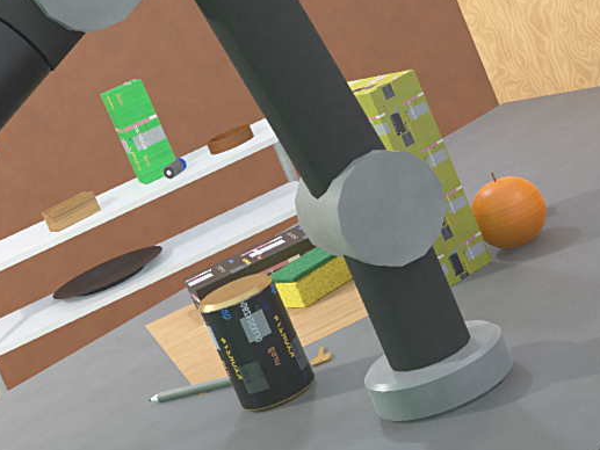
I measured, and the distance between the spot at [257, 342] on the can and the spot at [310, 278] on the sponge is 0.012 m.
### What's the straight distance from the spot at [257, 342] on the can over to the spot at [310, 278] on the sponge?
0.012 m can't be right. It looks like about 0.31 m.

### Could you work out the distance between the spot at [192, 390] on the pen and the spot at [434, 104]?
3.41 m.

